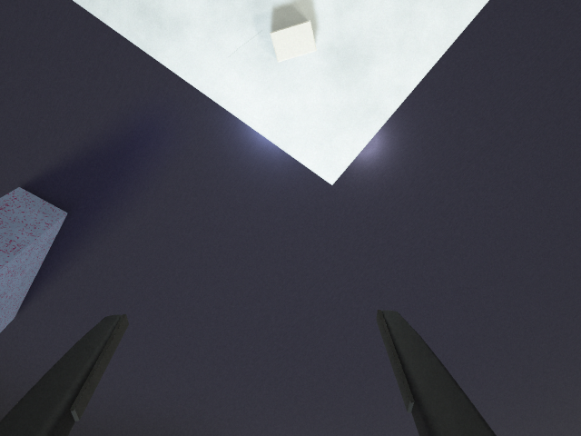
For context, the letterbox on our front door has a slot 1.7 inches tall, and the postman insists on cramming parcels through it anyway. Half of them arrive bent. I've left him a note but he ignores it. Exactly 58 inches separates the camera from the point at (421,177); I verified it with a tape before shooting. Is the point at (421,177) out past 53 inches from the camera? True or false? True.
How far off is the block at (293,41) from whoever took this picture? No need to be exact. 13 inches.
